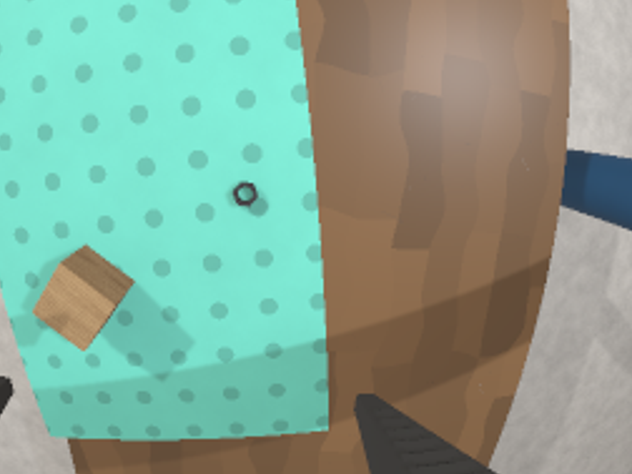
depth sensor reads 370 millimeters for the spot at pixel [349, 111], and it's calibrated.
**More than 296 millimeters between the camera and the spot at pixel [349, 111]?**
Yes.

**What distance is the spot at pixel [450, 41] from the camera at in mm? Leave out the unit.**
364

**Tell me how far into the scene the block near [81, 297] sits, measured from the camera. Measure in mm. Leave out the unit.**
322

